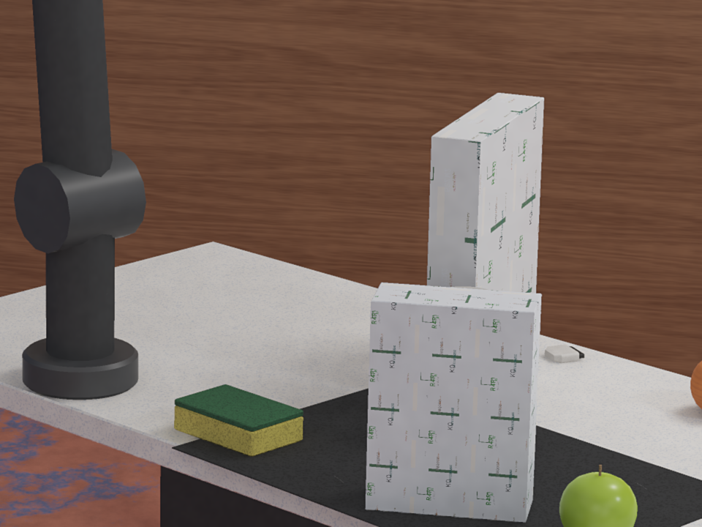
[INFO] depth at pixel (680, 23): 5.47 metres
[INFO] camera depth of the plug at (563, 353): 3.23 metres
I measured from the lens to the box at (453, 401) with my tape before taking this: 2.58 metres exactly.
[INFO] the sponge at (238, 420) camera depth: 2.75 metres
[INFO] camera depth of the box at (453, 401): 2.58 metres
